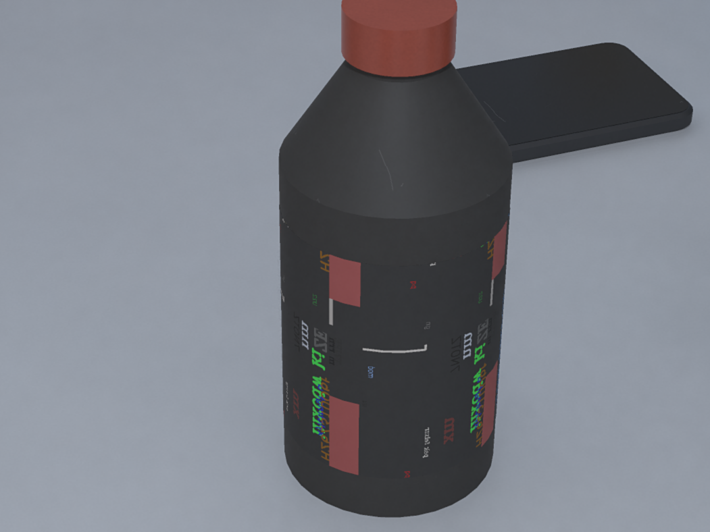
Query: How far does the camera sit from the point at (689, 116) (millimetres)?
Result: Depth: 694 mm.
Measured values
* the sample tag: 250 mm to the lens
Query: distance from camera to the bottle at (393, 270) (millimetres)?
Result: 458 mm, roughly.
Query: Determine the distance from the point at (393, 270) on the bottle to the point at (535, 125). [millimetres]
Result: I get 238 mm.
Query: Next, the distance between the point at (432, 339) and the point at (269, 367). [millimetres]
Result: Somewhere around 106 mm.
